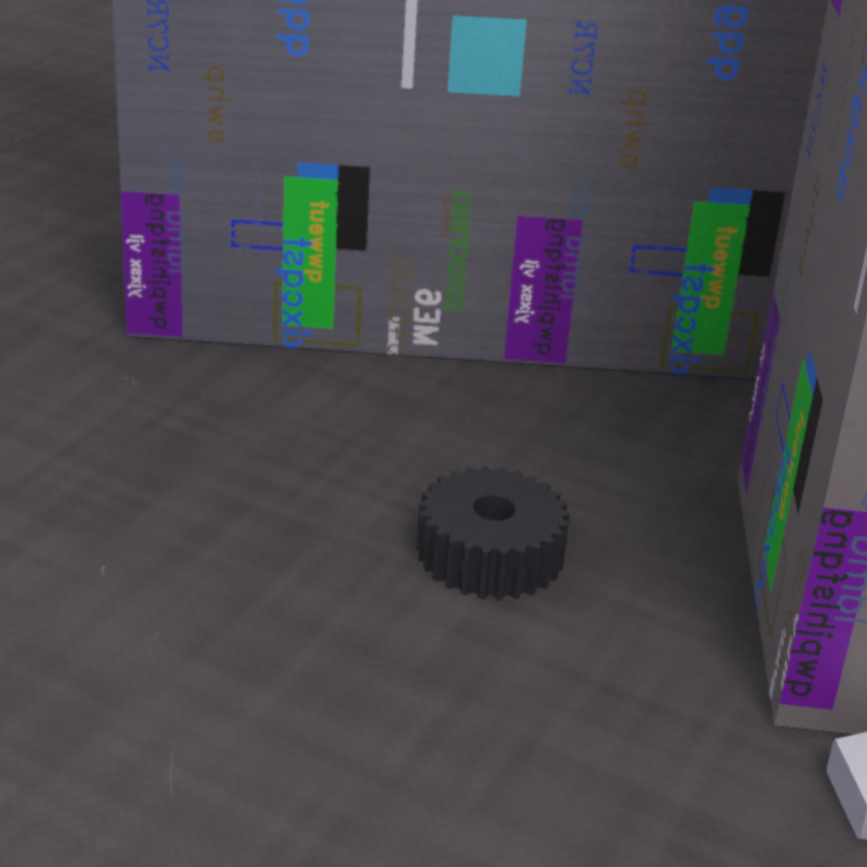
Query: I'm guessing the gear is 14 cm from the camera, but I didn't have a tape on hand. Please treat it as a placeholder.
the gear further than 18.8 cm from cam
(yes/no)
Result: yes
